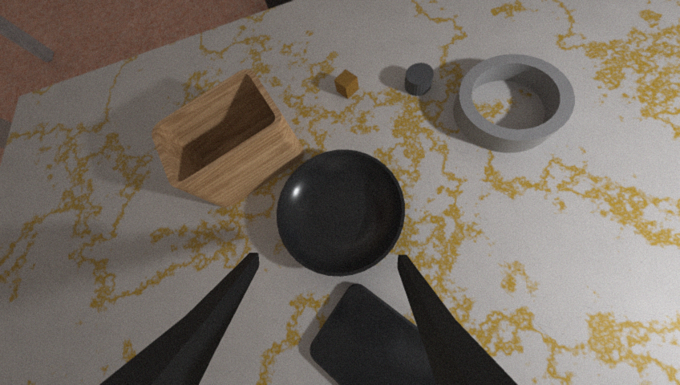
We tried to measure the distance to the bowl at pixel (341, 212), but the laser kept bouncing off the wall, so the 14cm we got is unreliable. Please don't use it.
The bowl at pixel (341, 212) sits 25.3cm from the camera.
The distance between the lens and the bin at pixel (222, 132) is 29.1cm.
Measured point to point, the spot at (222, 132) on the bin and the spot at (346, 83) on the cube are 15.4cm apart.
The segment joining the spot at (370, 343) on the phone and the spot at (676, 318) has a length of 23cm.
